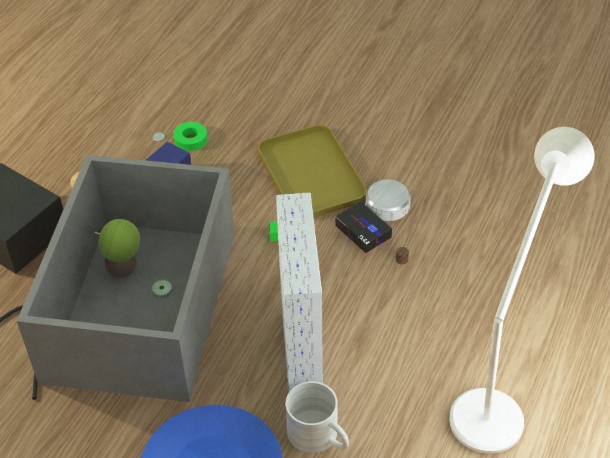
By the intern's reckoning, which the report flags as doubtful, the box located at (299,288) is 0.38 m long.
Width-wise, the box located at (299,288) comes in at 0.06 m.
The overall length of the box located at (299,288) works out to 0.3 m.
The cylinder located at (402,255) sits 1.96 m from the camera.
